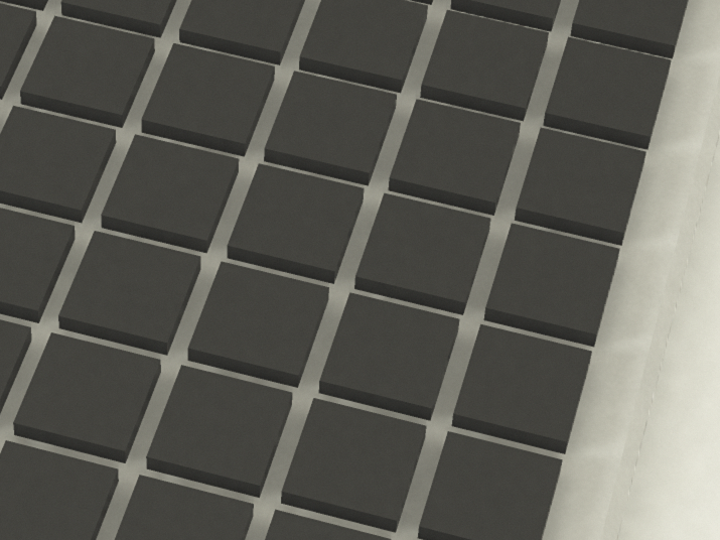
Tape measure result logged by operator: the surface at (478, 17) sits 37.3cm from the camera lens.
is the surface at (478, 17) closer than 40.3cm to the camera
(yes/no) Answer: Yes.
